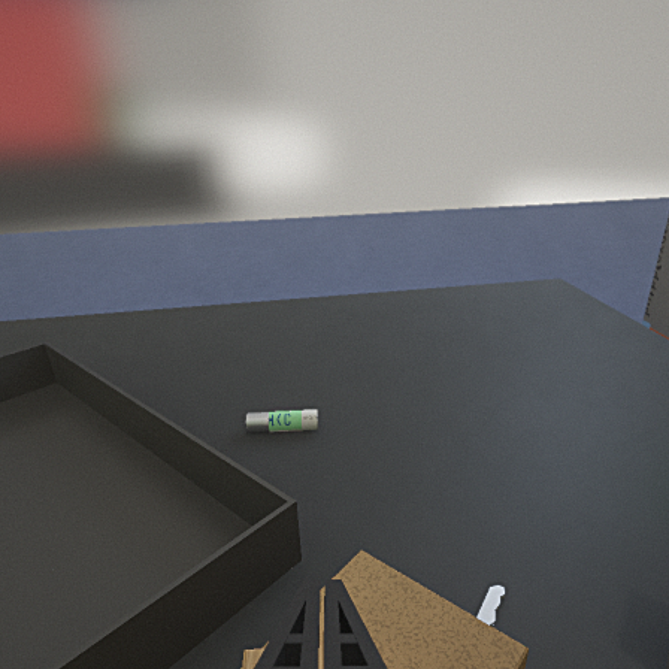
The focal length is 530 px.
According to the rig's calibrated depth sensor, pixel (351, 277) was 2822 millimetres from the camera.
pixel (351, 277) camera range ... 2822 millimetres
